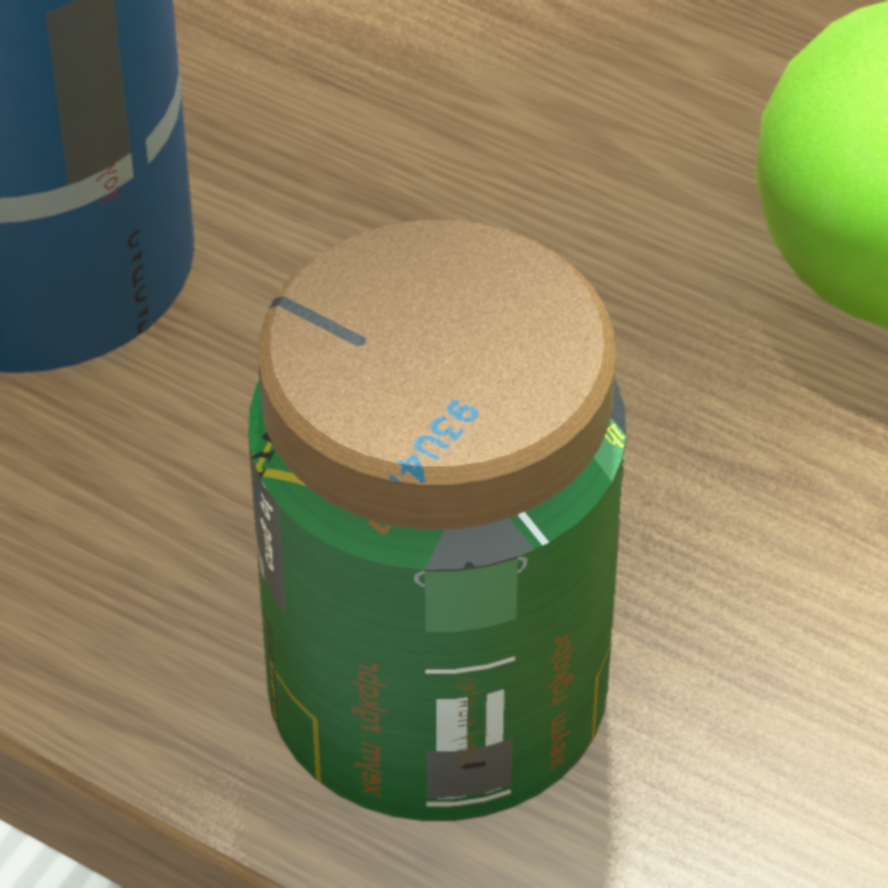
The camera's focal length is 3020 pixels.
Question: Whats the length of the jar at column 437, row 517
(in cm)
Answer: 10.7 centimeters

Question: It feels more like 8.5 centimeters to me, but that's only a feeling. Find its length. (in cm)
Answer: 10.7 centimeters

